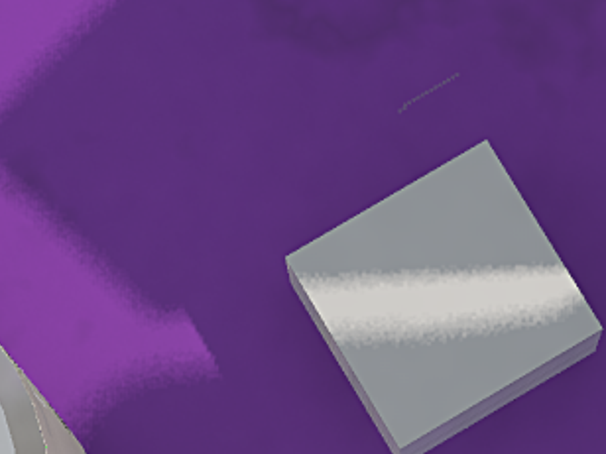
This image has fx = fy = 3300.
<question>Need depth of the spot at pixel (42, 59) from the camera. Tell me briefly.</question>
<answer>0.6 m, roughly.</answer>
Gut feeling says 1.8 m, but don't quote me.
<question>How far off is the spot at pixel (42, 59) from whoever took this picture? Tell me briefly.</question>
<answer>Maybe 0.6 m.</answer>
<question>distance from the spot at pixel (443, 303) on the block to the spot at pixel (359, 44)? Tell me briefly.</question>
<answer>It's about 0.06 m.</answer>
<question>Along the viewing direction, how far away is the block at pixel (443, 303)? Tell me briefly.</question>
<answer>I'd say 0.562 m.</answer>
